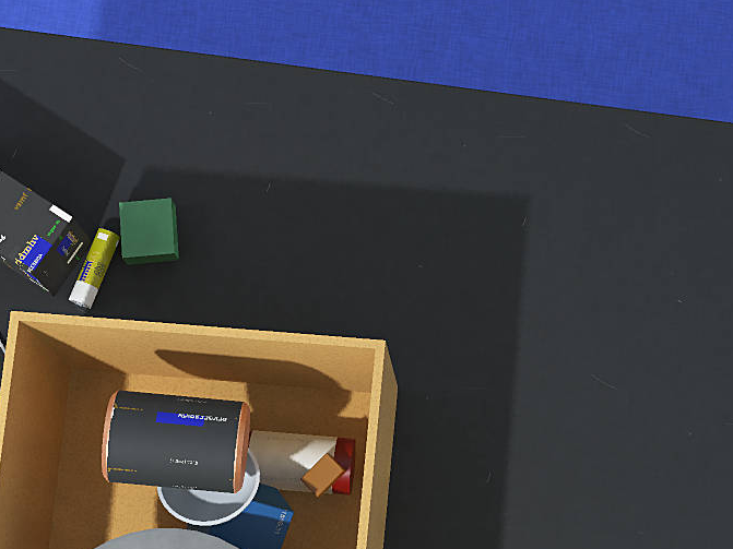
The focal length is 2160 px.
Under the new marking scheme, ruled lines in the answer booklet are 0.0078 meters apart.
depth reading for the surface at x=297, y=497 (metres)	1.91
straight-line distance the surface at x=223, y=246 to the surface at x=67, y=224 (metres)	0.16
